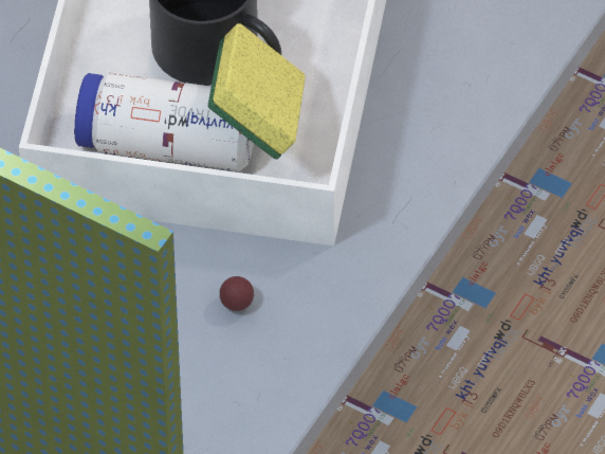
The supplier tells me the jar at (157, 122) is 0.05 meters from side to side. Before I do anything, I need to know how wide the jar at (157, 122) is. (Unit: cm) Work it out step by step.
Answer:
Real span ≈ 5.0 cm (given)
So the width is 5.0 cm.
